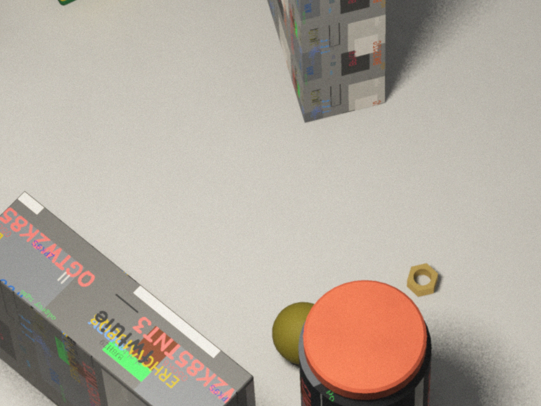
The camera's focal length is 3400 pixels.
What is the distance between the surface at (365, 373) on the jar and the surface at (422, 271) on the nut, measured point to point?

Just about 0.6 feet.

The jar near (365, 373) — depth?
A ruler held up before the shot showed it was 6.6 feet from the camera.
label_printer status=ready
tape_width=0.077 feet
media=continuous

It's 6.6 feet away.

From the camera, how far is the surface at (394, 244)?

The camera is 7.2 feet from the surface at (394, 244).

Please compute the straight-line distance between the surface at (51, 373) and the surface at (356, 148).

It comes to 0.9 feet.

